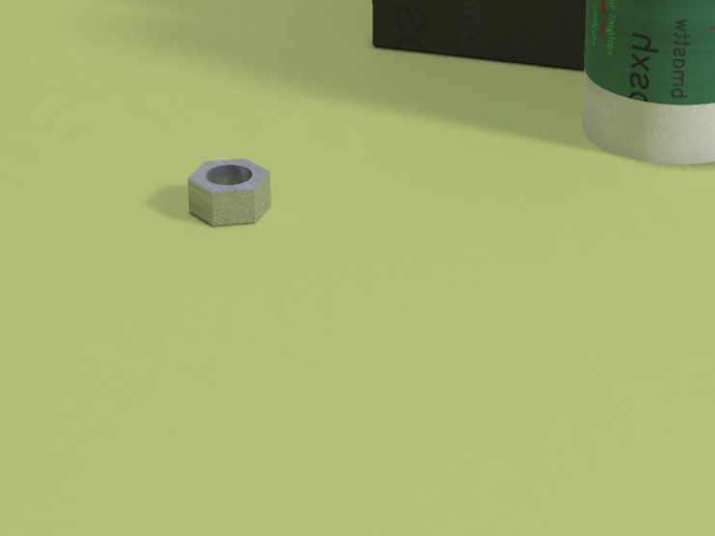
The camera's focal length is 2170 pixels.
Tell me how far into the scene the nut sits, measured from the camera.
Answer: 476 mm
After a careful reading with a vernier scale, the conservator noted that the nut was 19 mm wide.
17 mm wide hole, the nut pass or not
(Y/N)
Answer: N
